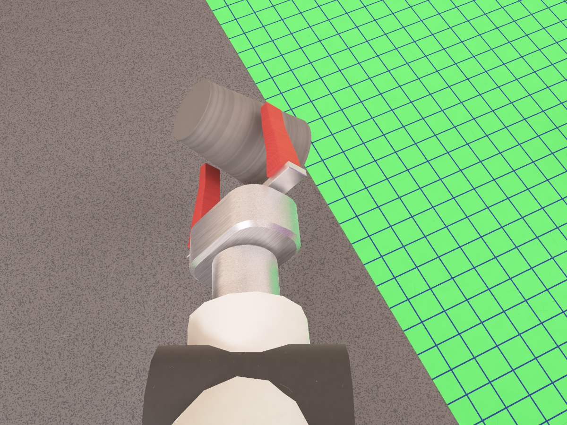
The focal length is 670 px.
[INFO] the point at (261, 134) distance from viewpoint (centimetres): 51.3
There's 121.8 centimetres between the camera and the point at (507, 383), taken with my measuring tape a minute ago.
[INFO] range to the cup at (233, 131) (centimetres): 50.3
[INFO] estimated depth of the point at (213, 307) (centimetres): 39.6
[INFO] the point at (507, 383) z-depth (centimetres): 121.8
